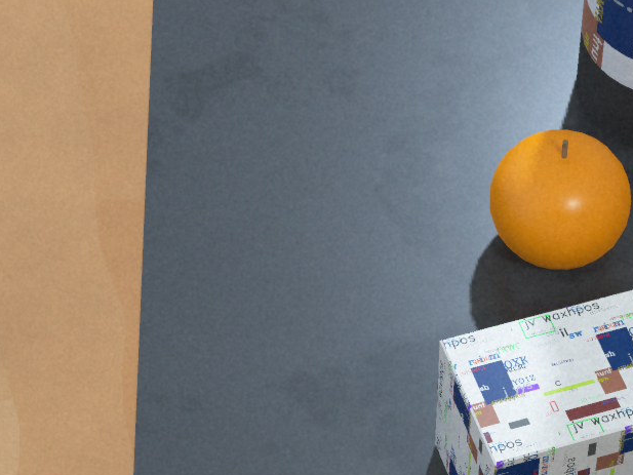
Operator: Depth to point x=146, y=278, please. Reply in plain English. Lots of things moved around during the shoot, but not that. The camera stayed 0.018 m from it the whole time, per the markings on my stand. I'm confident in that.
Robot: That 0.018 m doesn't fit this picture. I'd estimate 1.234 m.
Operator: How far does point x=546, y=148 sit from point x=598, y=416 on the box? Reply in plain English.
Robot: That's roughly 0.162 m.
